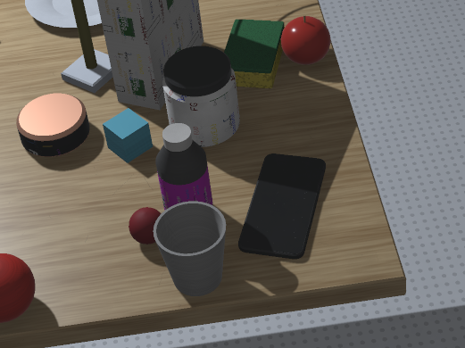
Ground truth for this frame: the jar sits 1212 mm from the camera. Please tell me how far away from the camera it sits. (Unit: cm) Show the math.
Depth = 121.2 cm, as given
There's nothing to calculate: the depth is 121.2 cm.
